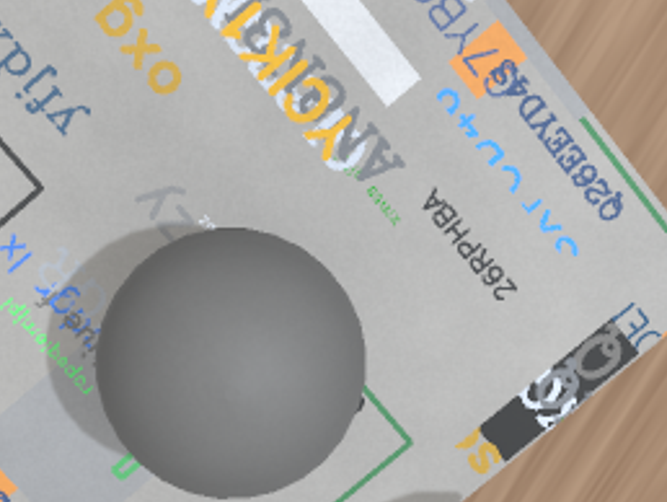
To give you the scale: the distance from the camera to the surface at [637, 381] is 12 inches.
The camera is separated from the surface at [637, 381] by 12 inches.
